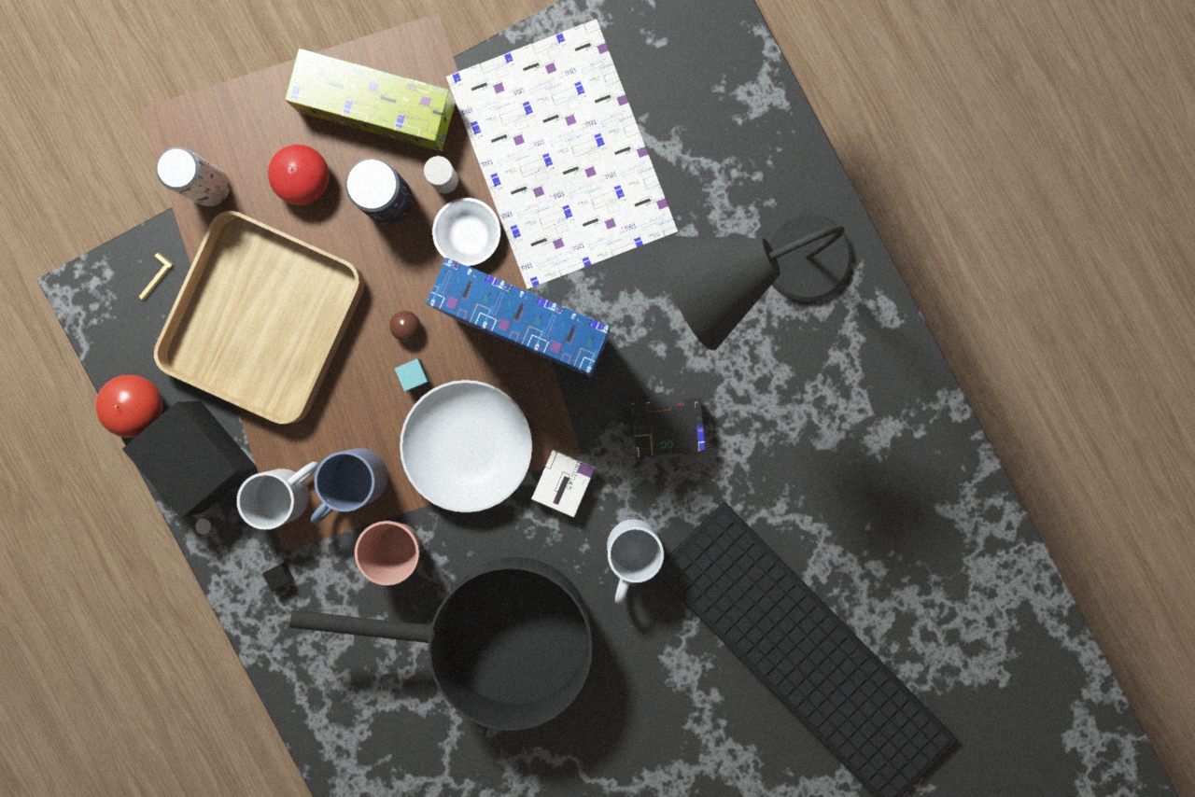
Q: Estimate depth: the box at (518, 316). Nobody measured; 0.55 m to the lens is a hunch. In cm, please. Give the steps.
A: Actual size ≈ 19.8 cm
Endpoints: (435, 281), (601, 352)
Apparent size = √((601 - 435)² + (352 - 281)²) = 181 px
Focal length ≈ 1270 px
Distance from the camera = focal length × actual size / apparent size = 1270 × 19.8 / 181 = 138.9 cm
